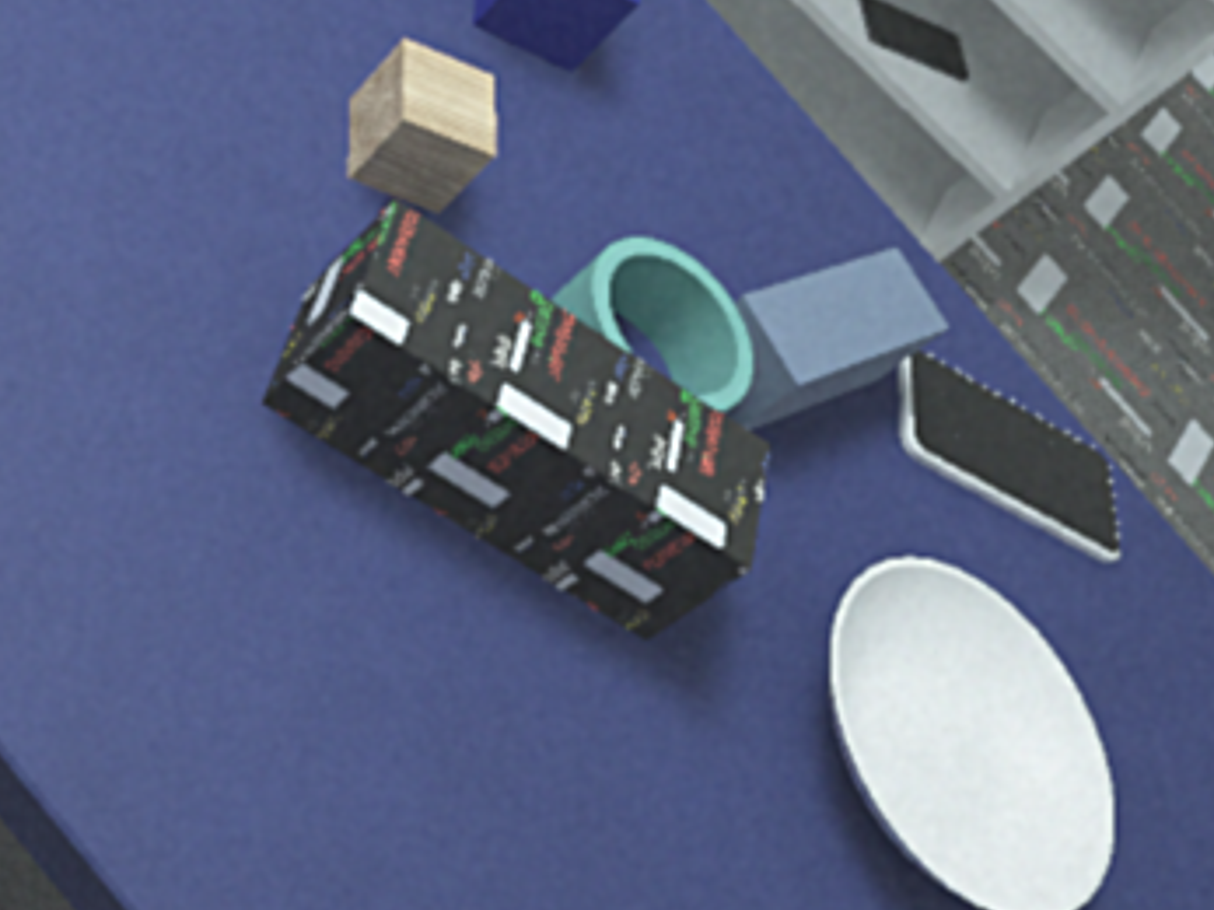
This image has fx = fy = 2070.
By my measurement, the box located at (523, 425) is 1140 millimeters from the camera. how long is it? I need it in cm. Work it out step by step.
Depth = 114.0 cm (from the question)
Edge pixels: (308, 289), (751, 562)
Apparent size = sqrt((751 - 308)^2 + (562 - 289)^2) = 520 px
Actual size = depth * apparent size / focal length = 114.0 * 520 / 2070 = 28.6 cm
